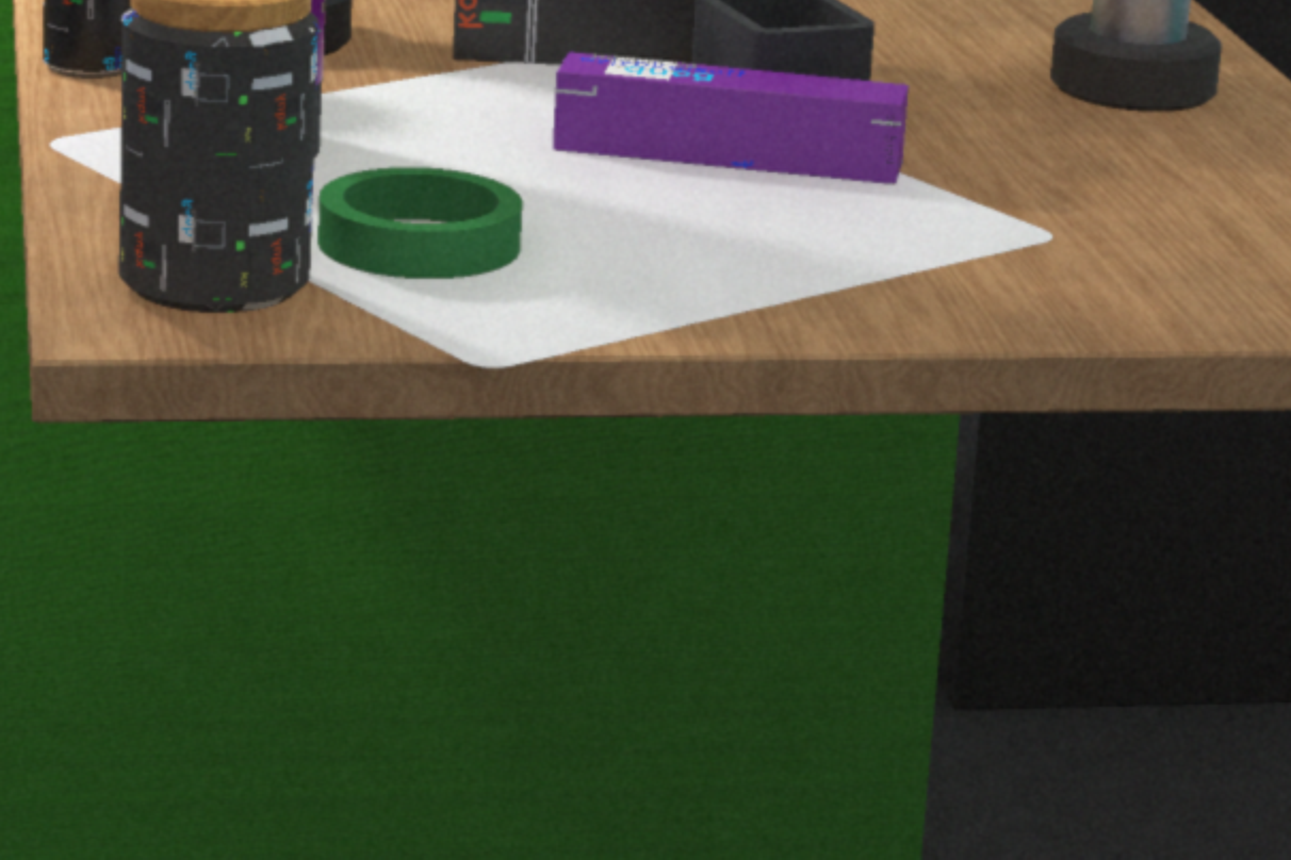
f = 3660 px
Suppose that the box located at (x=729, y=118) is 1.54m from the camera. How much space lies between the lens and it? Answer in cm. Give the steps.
Distance = 154.0 cm (from the question)
So the depth is 154.0 cm.
